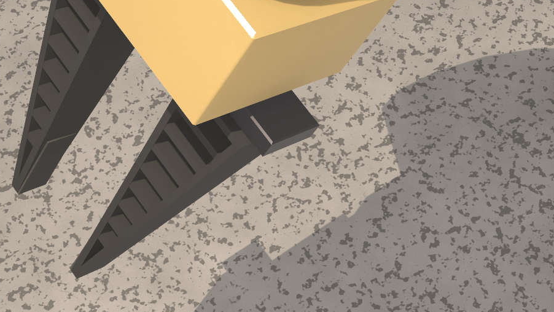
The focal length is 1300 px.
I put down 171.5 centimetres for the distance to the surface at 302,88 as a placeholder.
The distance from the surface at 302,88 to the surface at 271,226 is 10.8 centimetres.
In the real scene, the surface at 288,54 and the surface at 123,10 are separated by 4.2 centimetres, point to point.
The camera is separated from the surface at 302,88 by 86.5 centimetres.
